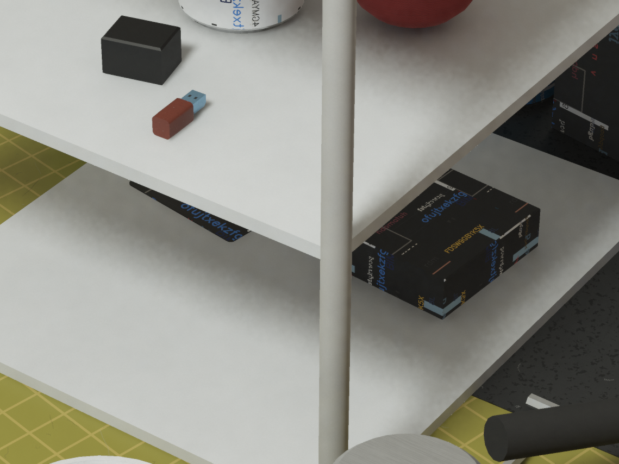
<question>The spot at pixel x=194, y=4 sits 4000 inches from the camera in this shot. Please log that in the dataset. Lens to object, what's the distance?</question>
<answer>About 49.2 inches, going by the photo. Is 4000 inches a typo?</answer>
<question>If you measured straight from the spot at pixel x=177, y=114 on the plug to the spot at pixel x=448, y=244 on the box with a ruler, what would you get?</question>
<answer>8.8 inches.</answer>
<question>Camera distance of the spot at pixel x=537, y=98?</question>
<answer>59.2 inches.</answer>
